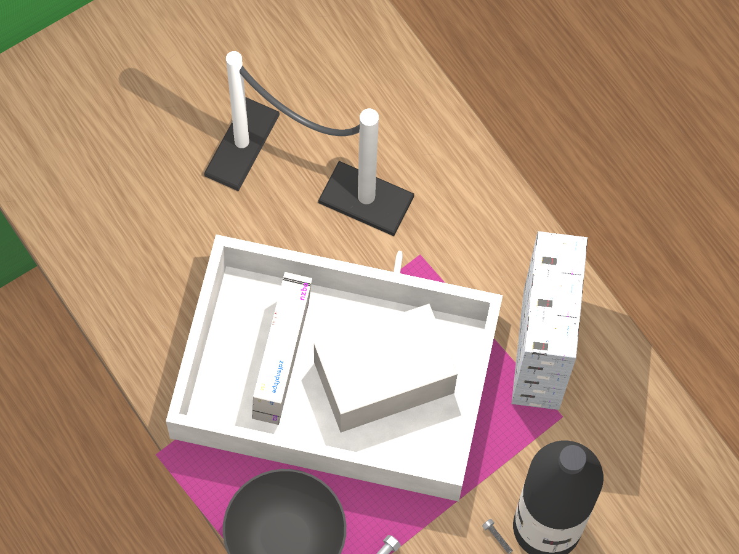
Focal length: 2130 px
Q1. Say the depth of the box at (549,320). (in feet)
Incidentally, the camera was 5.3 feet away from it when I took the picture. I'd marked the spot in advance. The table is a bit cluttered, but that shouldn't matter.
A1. 5.3 feet.

